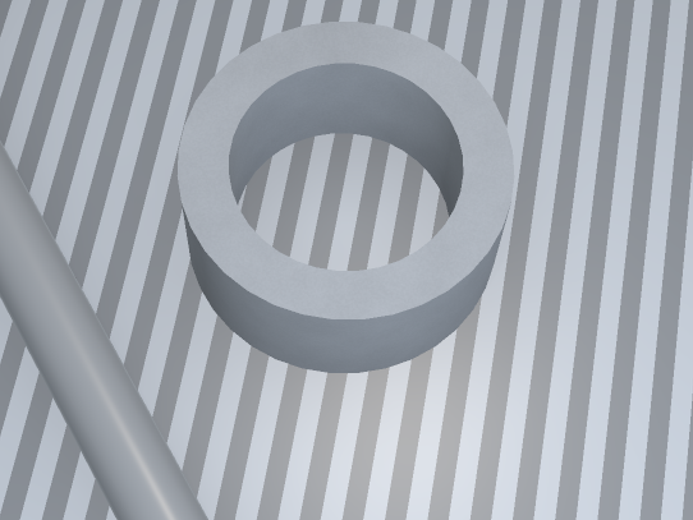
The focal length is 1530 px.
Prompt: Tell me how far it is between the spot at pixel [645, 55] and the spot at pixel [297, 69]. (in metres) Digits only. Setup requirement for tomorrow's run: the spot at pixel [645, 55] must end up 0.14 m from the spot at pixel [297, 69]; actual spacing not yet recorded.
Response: 0.143

